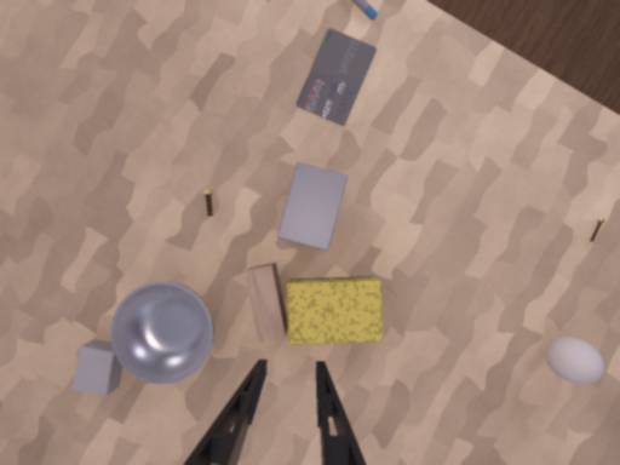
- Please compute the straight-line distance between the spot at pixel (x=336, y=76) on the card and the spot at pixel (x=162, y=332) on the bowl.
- Roughly 306 millimeters.
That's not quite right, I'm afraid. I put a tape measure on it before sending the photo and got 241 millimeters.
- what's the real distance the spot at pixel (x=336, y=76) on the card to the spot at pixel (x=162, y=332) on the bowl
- I get 241 millimeters.
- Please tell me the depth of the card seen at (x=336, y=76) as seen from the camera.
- It's 220 millimeters away.
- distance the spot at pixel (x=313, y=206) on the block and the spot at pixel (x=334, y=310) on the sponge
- 75 millimeters
